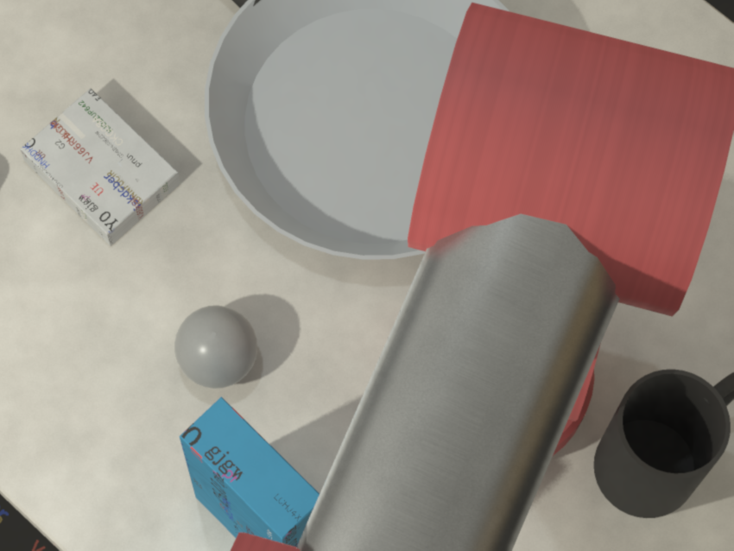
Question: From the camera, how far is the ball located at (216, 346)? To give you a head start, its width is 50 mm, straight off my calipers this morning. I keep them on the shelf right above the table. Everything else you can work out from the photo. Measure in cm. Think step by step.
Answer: Real size = 5.0 cm, as given
Opposite edges: (186, 375), (244, 317)
Size in the image = √((244 − 186)² + (375 − 317)²) = 82 px
Focal length ≈ 1950 px
Distance = focal length × real size ÷ size in the image = 1950 × 5.0 ÷ 82 = 118.9 cm
